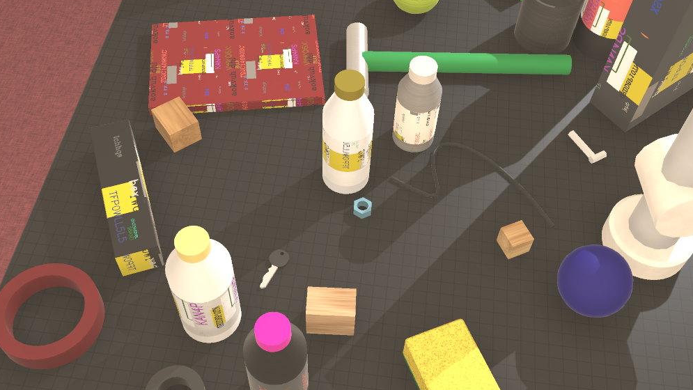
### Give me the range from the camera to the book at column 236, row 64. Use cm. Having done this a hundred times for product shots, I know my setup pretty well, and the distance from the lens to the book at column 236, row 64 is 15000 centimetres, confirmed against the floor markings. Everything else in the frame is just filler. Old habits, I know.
I think there's been a mix-up: it looks like 96.9 centimetres, not 15000 centimetres.

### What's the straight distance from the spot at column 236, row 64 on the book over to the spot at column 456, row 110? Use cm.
About 27.8 centimetres

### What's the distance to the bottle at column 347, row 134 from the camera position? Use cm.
About 79.2 centimetres

